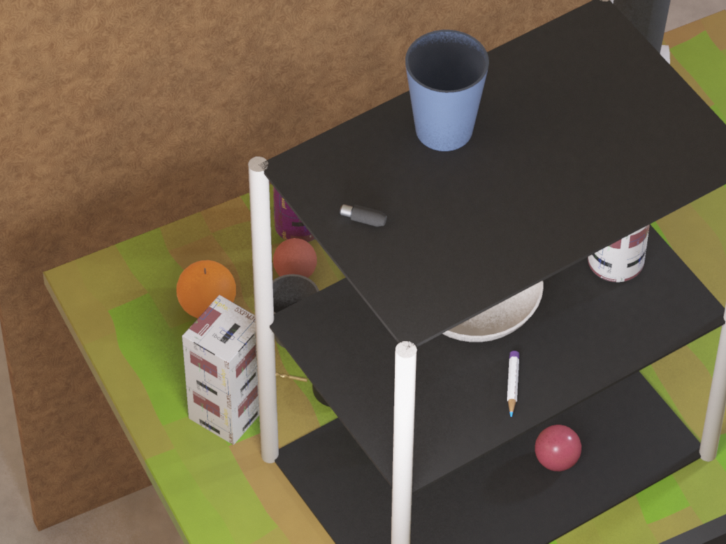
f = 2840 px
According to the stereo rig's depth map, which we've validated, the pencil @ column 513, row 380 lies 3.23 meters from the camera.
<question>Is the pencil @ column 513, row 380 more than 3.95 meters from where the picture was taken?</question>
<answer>nope</answer>
